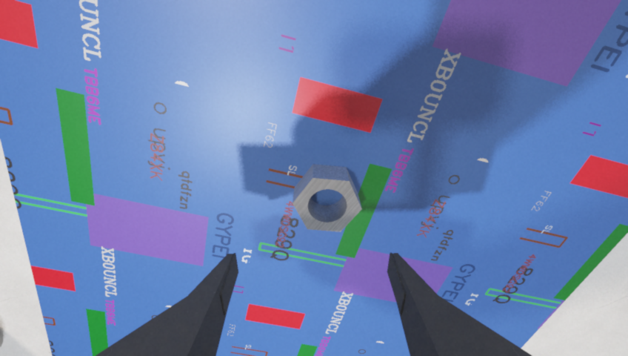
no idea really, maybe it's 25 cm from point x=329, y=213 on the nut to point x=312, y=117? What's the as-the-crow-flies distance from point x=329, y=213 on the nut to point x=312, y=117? 5 cm
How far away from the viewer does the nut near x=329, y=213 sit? 17 cm
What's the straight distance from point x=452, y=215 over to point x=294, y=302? 12 cm
